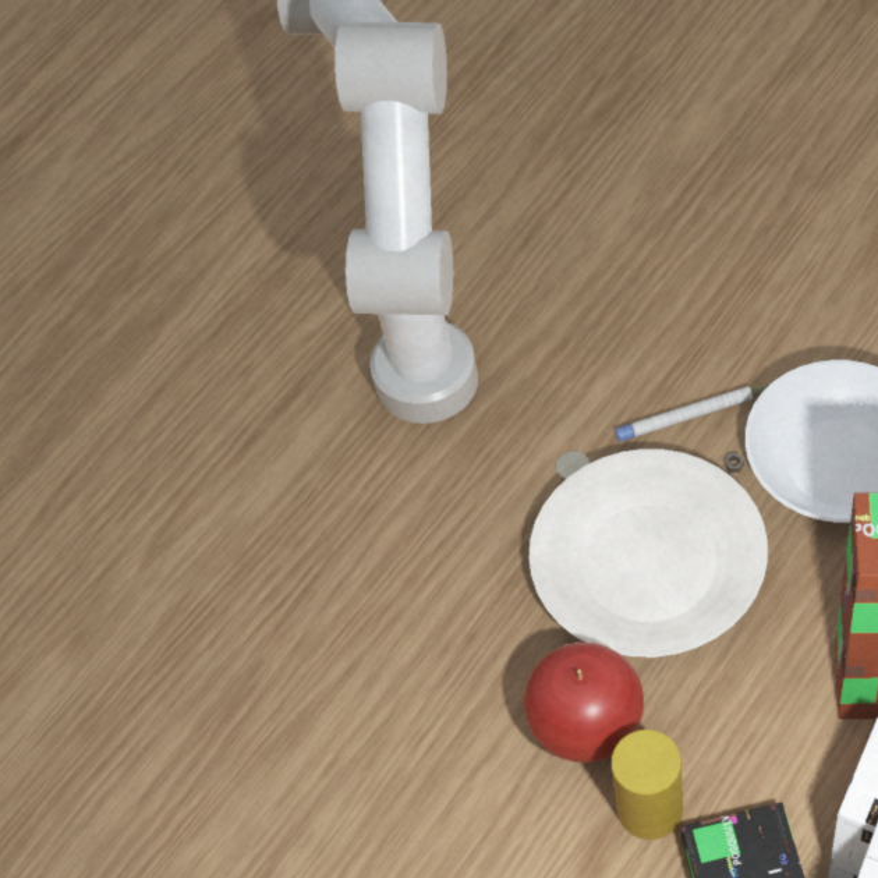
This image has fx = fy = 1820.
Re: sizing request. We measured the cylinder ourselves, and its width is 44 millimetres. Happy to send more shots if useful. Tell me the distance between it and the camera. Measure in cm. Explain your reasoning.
True size = 4.4 cm (given)
Opposite edges: (614, 786), (682, 783)
Size in pixels = sqrt((682 - 614)^2 + (786 - 783)^2) = 68 px
Depth = focal length * true size / size in pixels = 1820 * 4.4 / 68 = 117.8 cm
